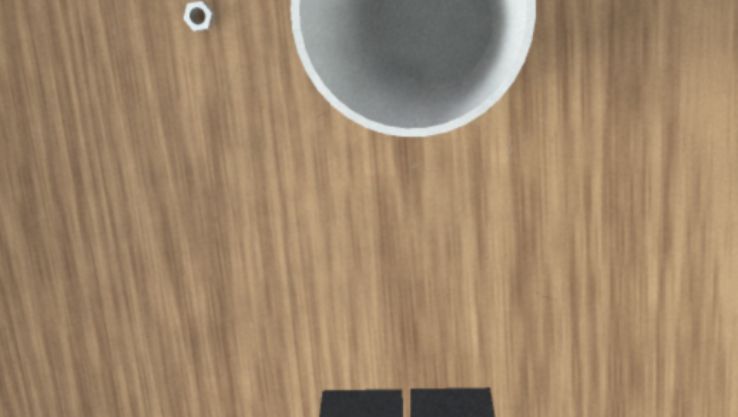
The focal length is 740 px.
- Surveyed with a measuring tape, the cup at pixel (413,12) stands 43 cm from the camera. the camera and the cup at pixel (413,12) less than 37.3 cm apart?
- no
